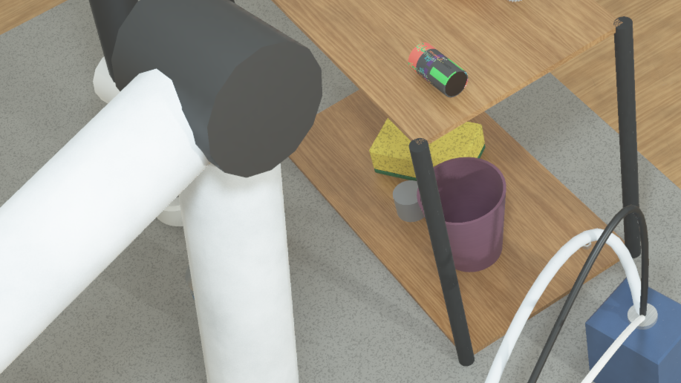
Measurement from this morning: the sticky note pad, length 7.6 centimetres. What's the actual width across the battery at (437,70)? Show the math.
Distance from the camera ≈ 110.6 cm
Edges: (428, 81), (447, 58)
Span in pixels = sqrt((447 - 428)^2 + (81 - 58)^2) = 30 px
Focal length ≈ 1320 px
Physical span = distance from the camera * span in pixels / focal length = 110.6 * 30 / 1320 = 2.5 cm
